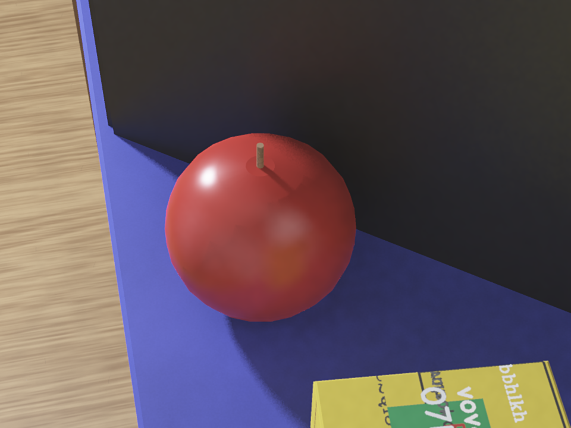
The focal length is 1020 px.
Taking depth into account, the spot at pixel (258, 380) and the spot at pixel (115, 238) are 9.1cm apart.
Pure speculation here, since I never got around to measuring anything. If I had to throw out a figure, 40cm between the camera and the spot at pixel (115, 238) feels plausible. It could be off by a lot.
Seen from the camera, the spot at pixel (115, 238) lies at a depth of 42.4cm.
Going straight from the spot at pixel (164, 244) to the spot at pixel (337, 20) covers 12.4cm.
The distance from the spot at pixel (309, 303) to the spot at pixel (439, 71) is 9.6cm.
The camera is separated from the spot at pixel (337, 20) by 35.6cm.
